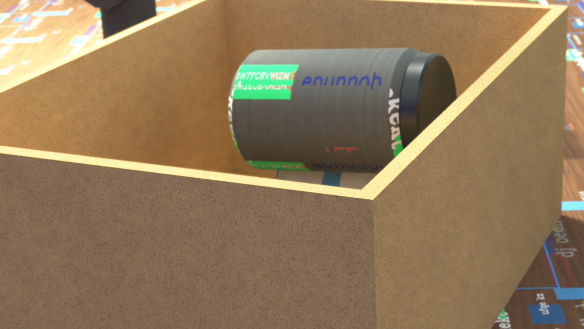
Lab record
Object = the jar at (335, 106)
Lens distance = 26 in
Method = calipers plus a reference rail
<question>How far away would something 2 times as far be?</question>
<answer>52 in</answer>
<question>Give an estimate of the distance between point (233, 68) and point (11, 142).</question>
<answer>~9.6 in</answer>
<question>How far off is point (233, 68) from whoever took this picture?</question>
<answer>~33.1 in</answer>
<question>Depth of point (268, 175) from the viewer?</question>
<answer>~33.8 in</answer>
